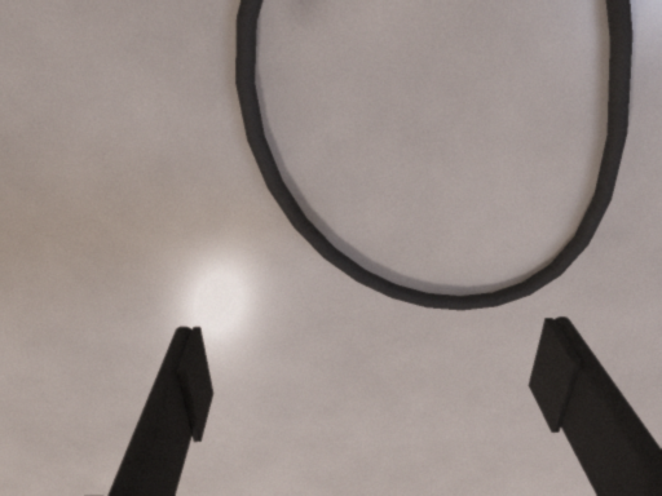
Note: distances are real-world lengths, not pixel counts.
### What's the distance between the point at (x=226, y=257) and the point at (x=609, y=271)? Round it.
17 centimeters.

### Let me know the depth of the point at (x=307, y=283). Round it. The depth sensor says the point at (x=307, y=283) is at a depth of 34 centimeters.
34 centimeters.

